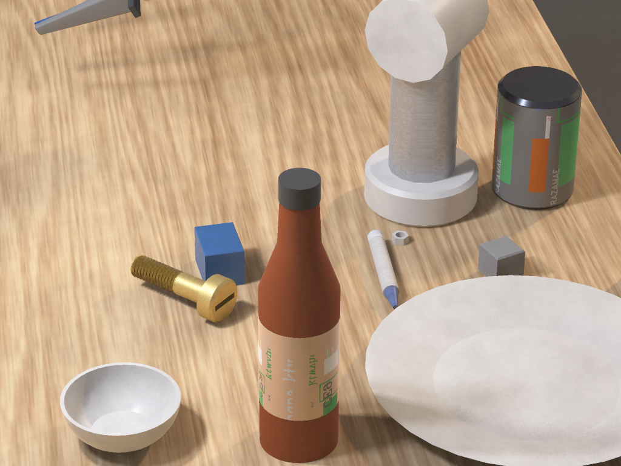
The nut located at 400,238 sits 1.82 m from the camera.
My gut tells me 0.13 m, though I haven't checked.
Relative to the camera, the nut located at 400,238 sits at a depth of 1.82 m.
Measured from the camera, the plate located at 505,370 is 1.66 m away.
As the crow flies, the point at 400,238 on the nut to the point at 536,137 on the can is 0.15 m.
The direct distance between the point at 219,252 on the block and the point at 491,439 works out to 0.3 m.
